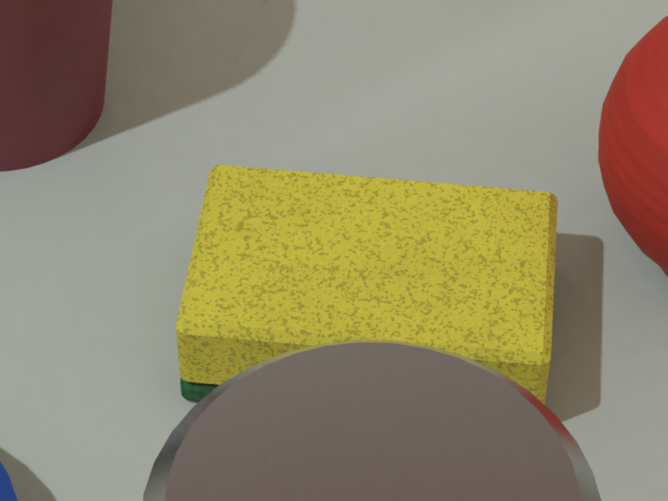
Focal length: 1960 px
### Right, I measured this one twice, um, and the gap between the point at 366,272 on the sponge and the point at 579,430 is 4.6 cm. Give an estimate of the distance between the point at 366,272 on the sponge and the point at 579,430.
Using the given value, 4.6 cm.

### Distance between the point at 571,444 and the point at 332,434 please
2.9 cm

